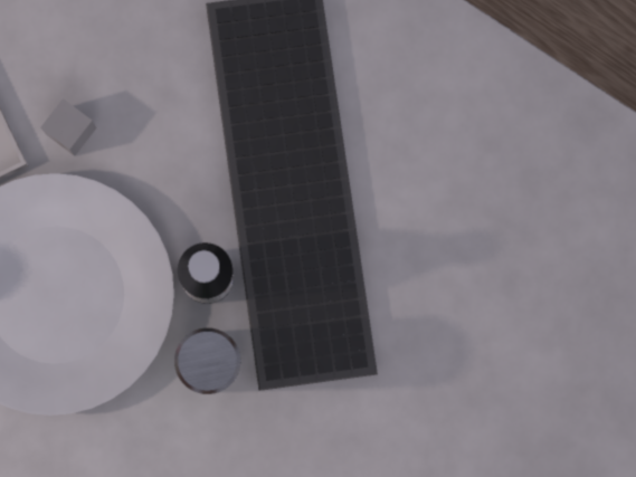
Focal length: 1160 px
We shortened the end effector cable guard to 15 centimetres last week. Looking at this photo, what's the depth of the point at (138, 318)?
About 125.2 centimetres.
